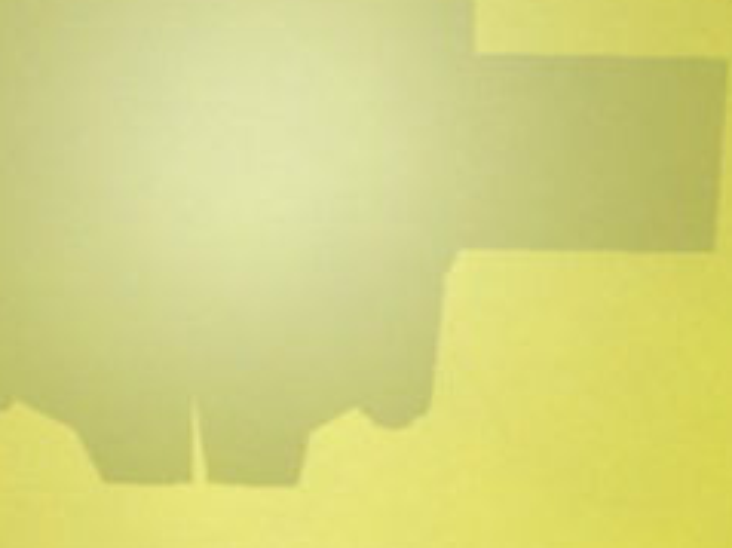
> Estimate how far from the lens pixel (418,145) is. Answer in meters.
Depth: 0.129 m.
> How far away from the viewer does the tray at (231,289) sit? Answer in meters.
Approximately 0.128 m.
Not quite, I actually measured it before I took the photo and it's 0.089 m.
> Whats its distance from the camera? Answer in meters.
No need to estimate: it's 0.089 m.
